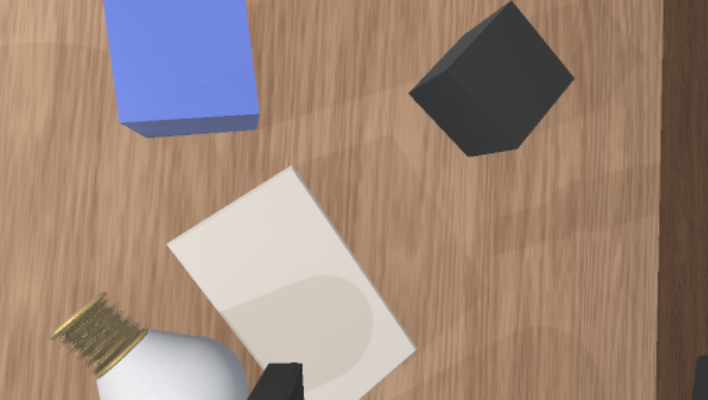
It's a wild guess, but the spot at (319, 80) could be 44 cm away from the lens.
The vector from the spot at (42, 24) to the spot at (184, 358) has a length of 11 cm.
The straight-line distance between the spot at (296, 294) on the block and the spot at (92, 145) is 7.9 cm.
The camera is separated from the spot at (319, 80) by 16.9 cm.
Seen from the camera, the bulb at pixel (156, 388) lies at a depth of 12.8 cm.
